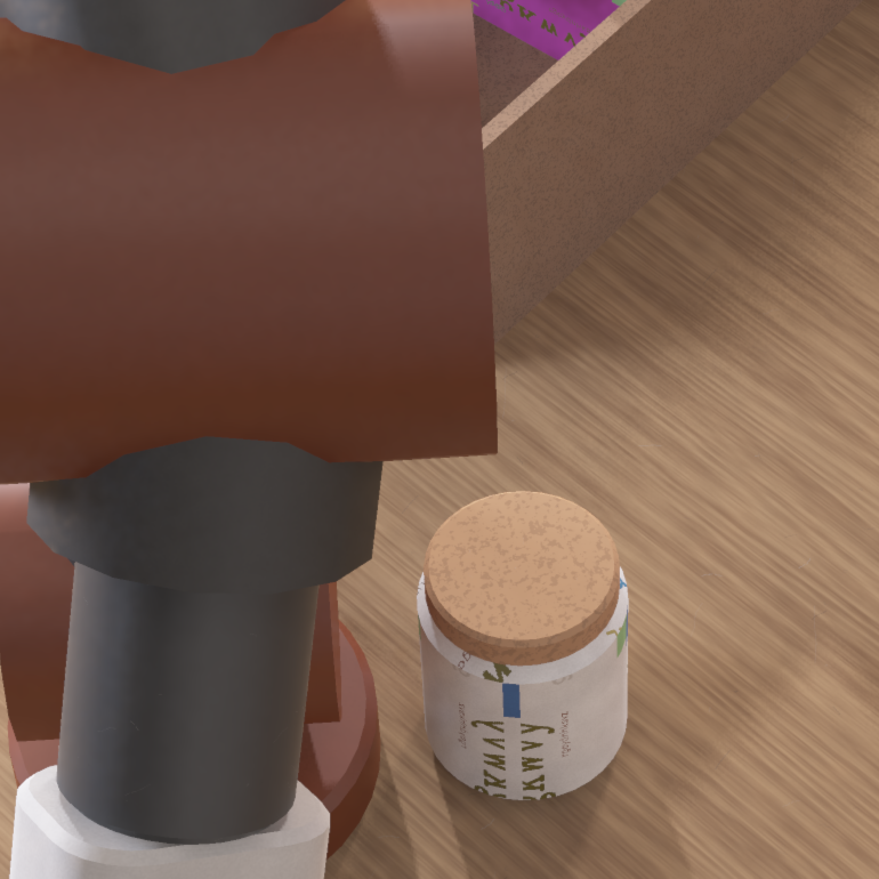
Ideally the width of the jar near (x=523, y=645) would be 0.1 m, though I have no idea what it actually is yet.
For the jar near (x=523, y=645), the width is 0.08 m.
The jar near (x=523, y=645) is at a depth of 1.27 m.
